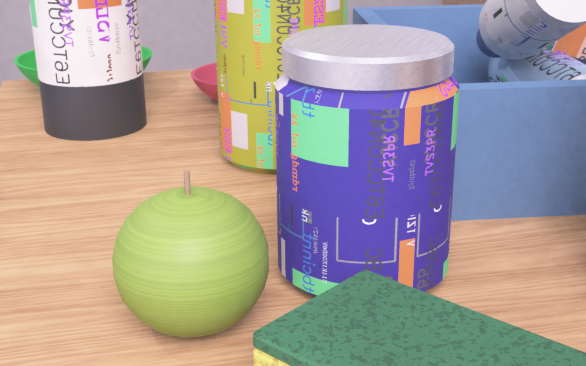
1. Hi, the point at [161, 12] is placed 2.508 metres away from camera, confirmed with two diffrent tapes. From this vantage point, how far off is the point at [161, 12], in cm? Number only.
250.8
